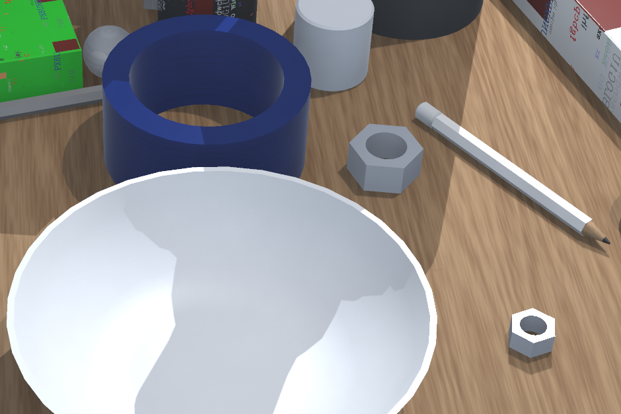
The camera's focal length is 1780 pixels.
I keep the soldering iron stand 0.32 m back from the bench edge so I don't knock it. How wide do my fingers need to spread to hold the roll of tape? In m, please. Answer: 0.1 m
